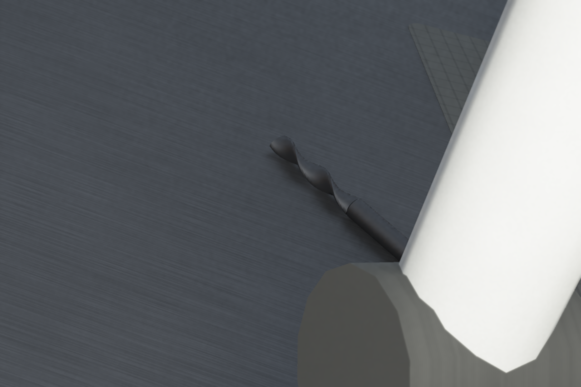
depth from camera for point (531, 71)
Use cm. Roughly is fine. Its depth is about 22 cm.
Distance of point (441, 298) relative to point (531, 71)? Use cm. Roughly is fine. approx 6 cm
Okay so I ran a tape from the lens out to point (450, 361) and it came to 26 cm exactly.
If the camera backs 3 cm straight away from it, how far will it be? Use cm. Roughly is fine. That comes to 29 cm.
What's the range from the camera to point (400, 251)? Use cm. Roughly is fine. The depth is 55 cm.
